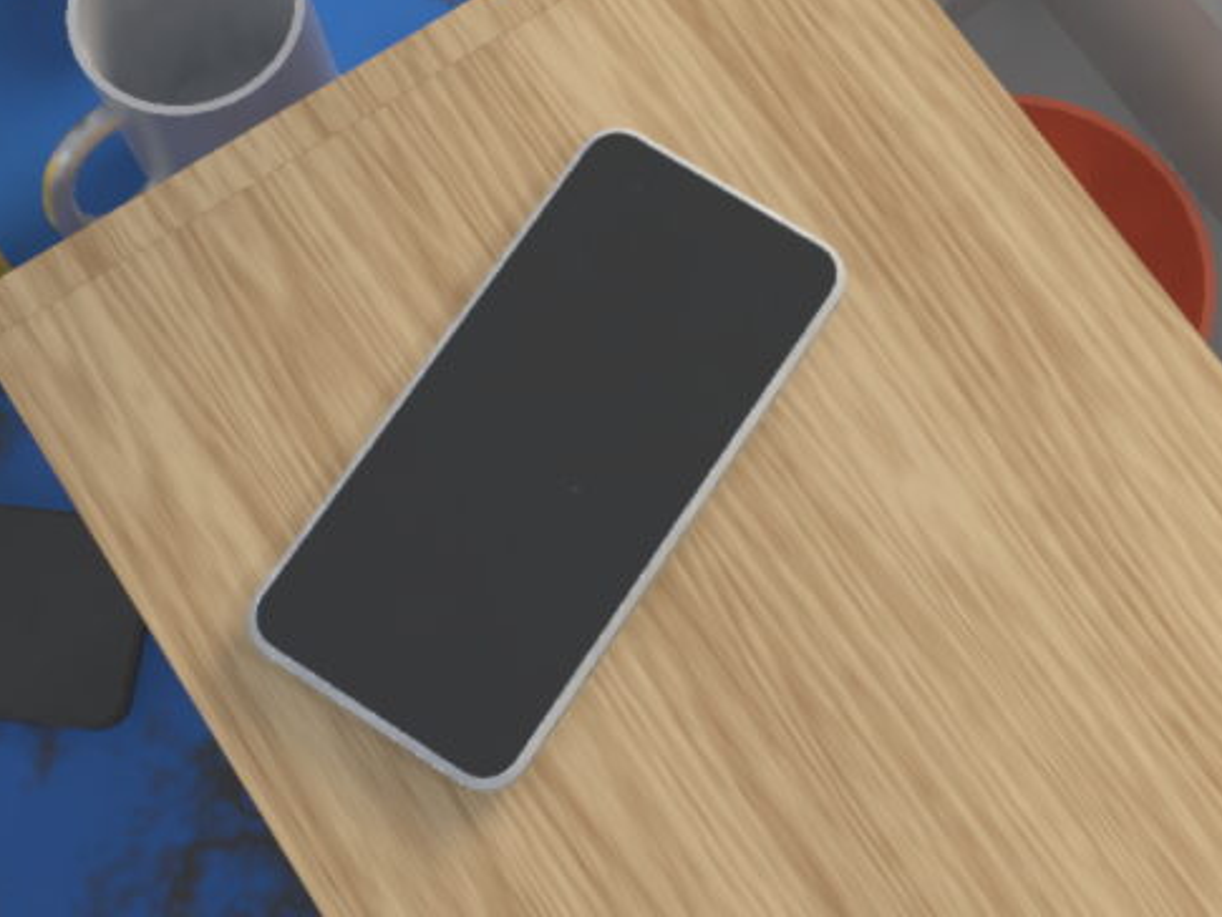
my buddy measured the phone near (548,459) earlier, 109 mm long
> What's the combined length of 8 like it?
872 mm
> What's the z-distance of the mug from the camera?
624 mm
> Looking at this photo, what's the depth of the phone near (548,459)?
403 mm
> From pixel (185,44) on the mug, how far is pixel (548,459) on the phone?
264 mm
